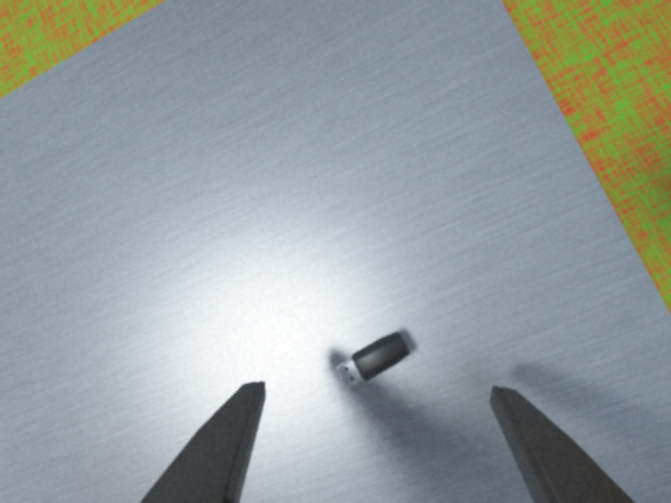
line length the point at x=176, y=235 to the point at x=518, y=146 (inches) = 5
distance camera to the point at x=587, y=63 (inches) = 6
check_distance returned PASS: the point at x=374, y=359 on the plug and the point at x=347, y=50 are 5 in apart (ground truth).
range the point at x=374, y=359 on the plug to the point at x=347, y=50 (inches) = 5
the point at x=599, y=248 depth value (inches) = 6
